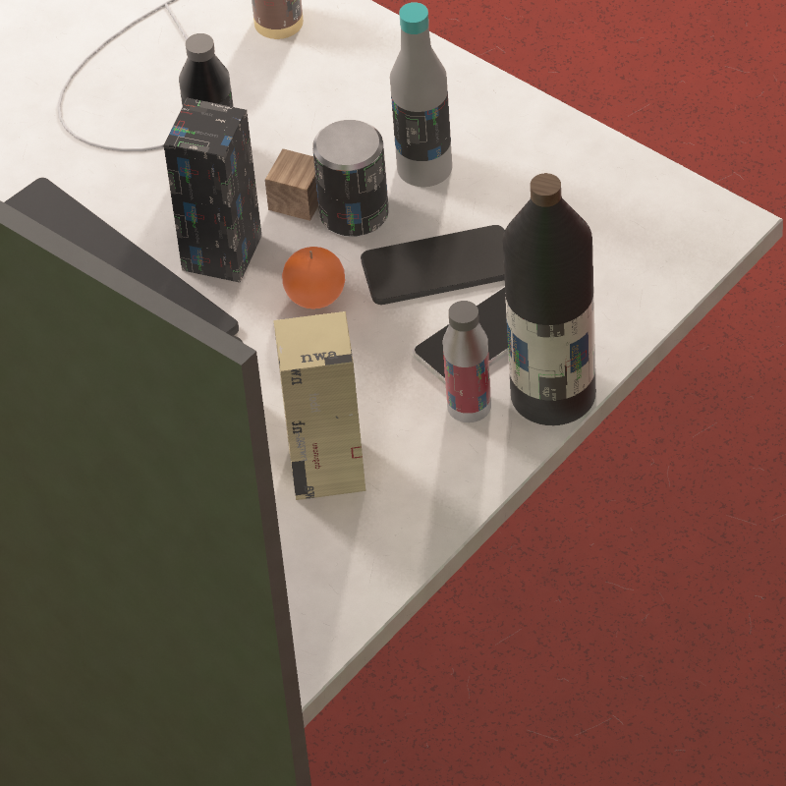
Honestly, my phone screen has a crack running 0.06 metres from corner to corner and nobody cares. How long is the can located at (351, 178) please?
I'd put the can located at (351, 178) at 0.13 metres.
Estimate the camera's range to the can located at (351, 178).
Depth: 4.02 metres.
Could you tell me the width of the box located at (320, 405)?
It's about 0.07 metres across.
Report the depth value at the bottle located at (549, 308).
Roughly 3.79 metres from the viewpoint.
